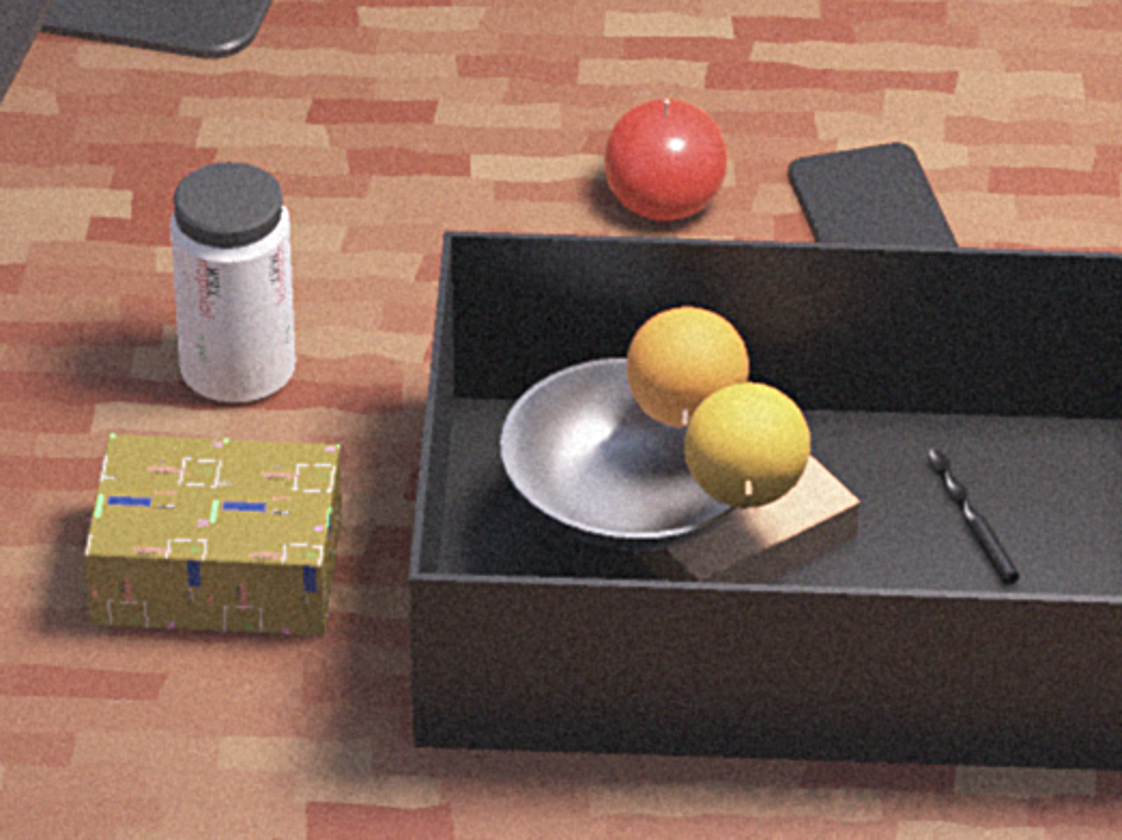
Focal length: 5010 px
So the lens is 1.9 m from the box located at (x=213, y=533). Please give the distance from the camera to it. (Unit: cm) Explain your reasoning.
Distance = 190.0 cm (your figure)
So the depth is 190.0 cm.
